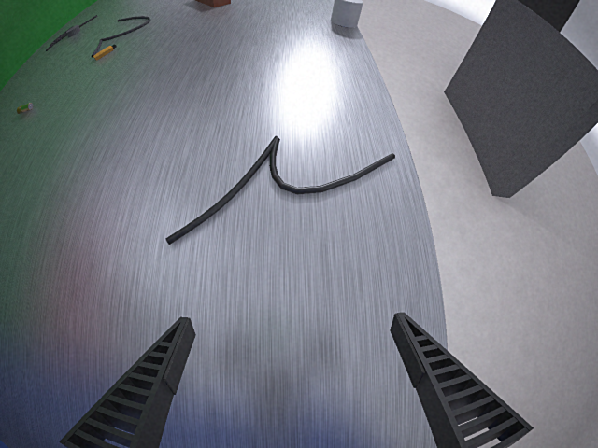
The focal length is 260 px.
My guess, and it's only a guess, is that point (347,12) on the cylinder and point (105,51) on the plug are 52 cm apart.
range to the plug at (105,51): 30.6 cm
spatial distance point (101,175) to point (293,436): 29.9 cm
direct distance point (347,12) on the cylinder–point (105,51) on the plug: 46.5 cm
